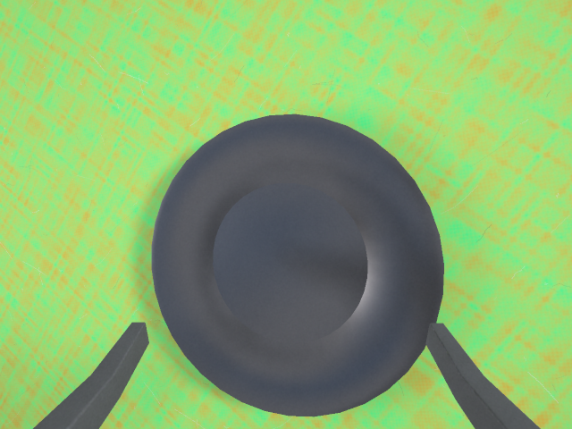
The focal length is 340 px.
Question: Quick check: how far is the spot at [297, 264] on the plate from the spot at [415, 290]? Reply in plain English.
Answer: Roughly 0.064 metres.

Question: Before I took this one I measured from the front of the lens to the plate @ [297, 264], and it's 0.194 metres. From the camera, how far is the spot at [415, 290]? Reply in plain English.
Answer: Depth: 0.168 metres.

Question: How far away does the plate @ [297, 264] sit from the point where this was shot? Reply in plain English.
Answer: 0.194 metres.

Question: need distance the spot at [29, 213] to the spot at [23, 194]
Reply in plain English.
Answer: 0.015 metres

